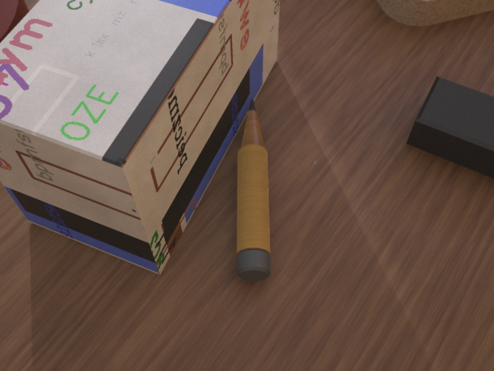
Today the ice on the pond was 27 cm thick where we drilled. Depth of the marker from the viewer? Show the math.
Physical size ≈ 1.3 cm
Edge pixels: (237, 190), (268, 190)
Size in the image = 268 - 237 = 31 px
Focal length ≈ 560 px
Distance = focal length · physical size / size in the image = 560 · 1.3 / 31 = 23.5 cm
